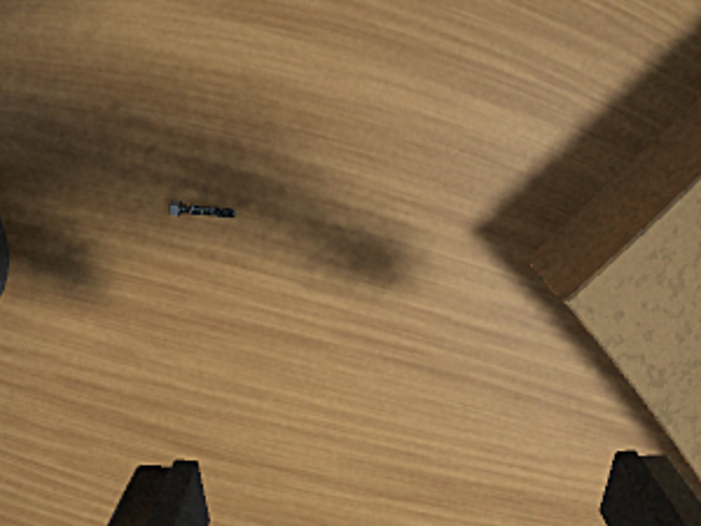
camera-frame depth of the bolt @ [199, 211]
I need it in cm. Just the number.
16.1
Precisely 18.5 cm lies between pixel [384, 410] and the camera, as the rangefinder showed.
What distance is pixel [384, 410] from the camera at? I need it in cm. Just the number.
18.5
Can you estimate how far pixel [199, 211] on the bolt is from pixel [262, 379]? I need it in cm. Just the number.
5.9
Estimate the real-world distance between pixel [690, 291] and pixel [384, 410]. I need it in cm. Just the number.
10.5
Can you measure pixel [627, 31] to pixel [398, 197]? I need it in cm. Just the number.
8.7
